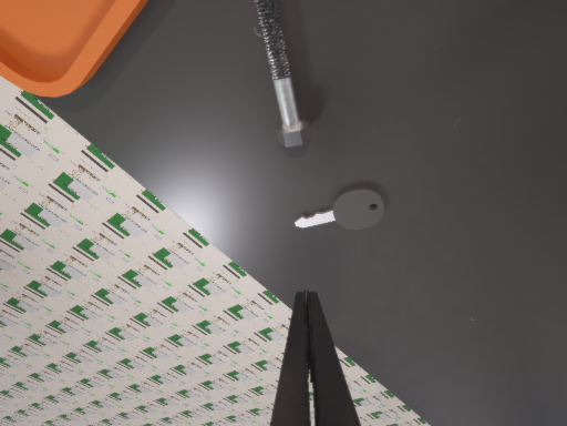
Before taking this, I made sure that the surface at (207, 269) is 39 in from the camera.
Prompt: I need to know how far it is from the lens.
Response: The depth is 39 in.

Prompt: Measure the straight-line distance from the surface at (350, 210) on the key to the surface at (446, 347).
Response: I get 4.6 in.

